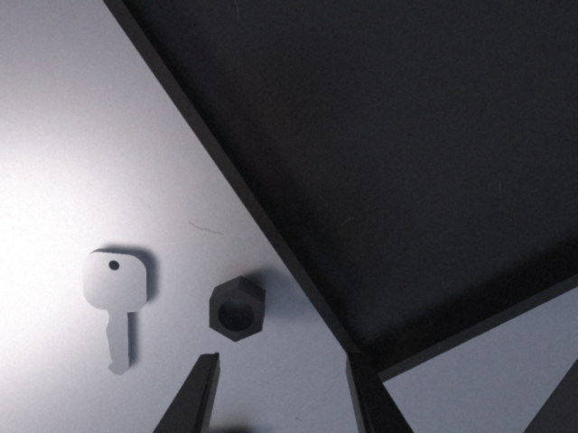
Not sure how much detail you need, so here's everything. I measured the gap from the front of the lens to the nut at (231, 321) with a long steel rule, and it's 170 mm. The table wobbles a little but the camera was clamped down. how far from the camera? 170 mm.
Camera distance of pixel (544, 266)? 161 mm.
